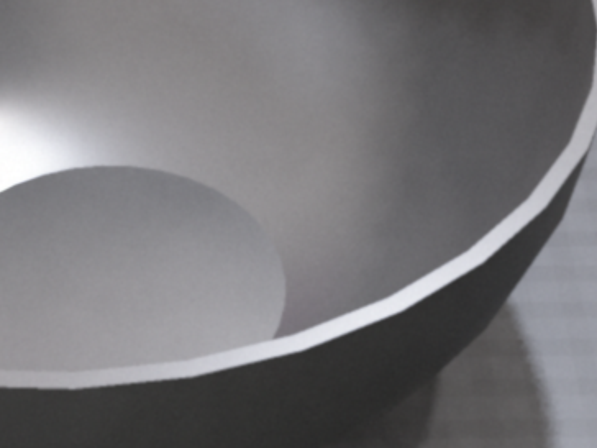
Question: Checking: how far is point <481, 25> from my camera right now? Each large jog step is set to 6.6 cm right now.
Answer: 35.8 cm

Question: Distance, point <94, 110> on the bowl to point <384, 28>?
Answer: 6.9 cm

